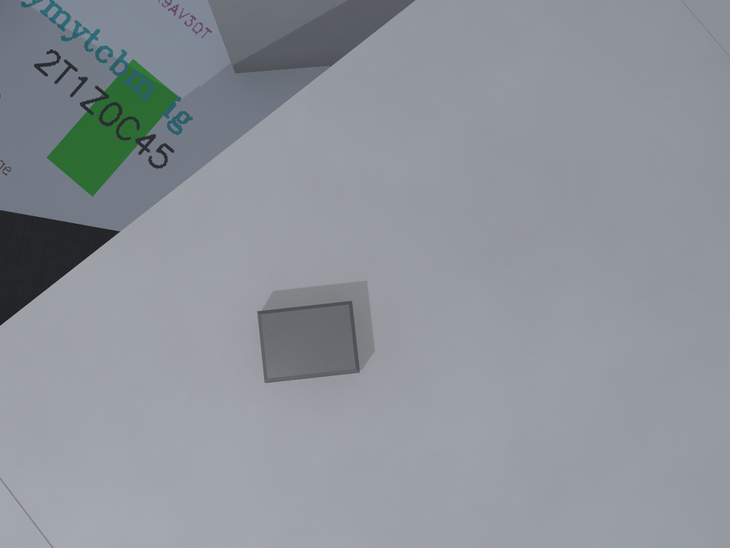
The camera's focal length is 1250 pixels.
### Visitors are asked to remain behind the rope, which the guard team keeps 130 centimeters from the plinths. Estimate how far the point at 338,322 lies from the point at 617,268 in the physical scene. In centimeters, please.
From the point at 617,268 to the point at 338,322 it is 10.4 centimeters.

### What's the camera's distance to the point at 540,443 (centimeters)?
Along the camera's viewing axis, the point at 540,443 is 44.8 centimeters out.

